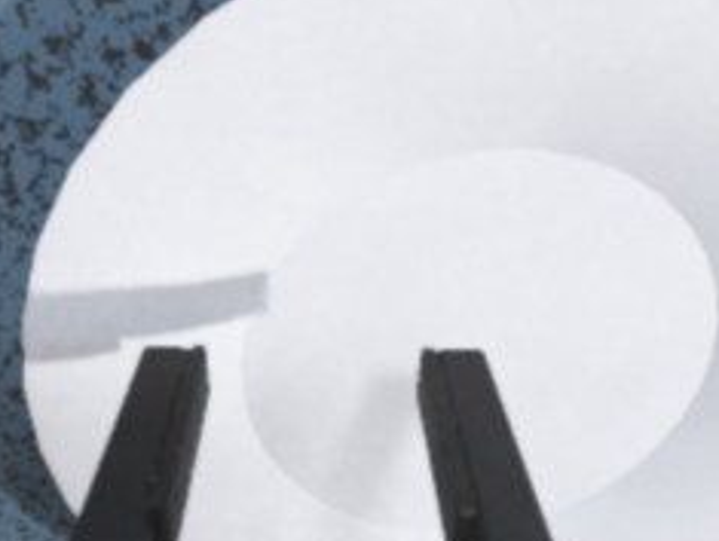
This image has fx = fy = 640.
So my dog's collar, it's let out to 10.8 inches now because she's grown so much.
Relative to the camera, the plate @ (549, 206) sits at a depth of 4.3 inches.
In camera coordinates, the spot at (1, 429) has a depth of 4.9 inches.
